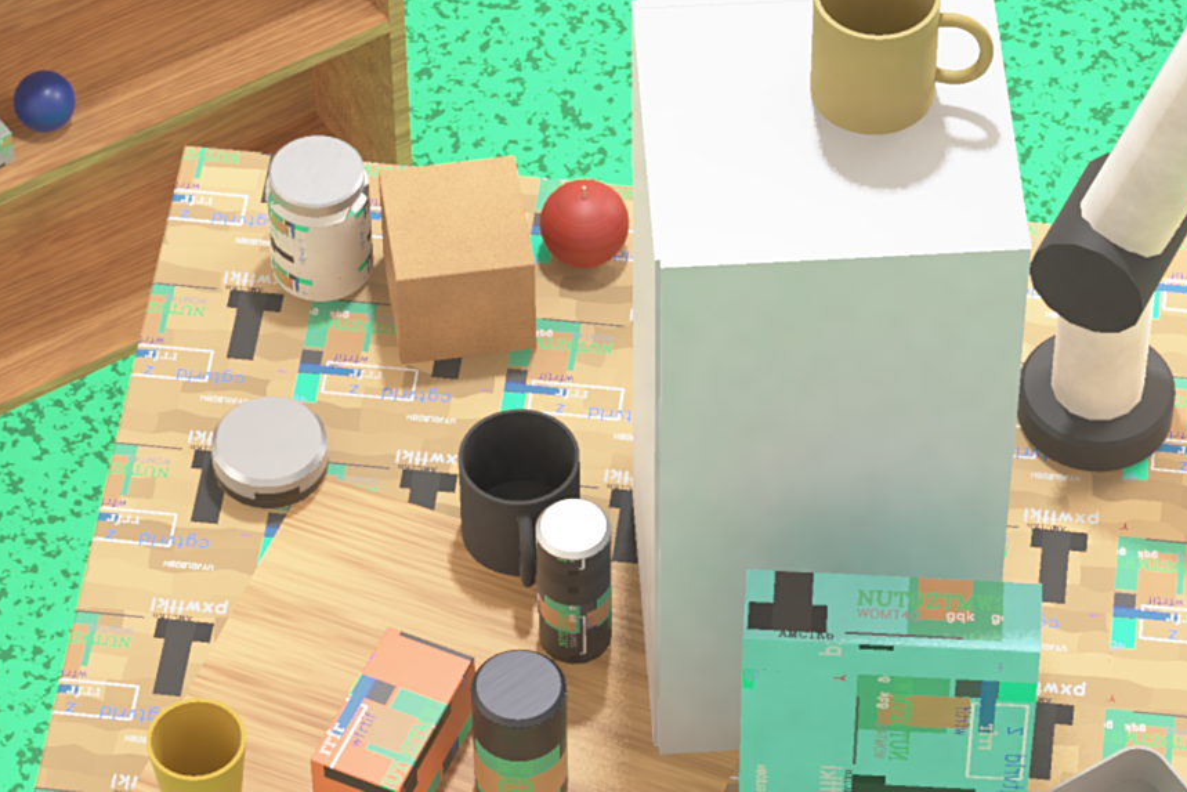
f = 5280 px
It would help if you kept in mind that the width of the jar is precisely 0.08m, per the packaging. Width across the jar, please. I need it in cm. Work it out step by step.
Actual size = 8.0 cm (from the question)
So the width is 8.0 cm.
